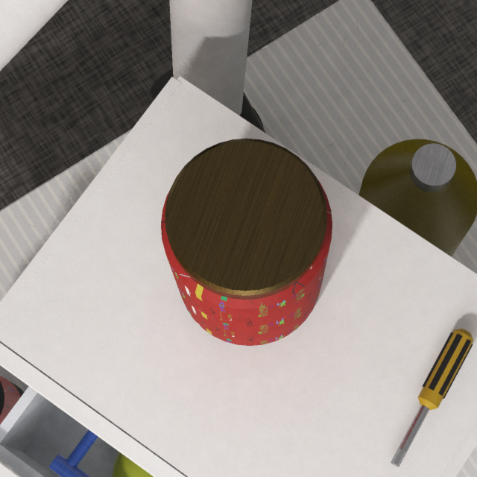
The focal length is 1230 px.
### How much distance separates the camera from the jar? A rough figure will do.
The camera is 62cm from the jar.

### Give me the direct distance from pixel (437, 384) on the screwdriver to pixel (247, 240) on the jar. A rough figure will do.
About 19cm.

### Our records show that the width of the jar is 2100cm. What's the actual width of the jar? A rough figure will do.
That 2100cm doesn't fit this picture. I'd estimate 9cm.

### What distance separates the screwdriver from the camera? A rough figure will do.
I'd say 74cm.

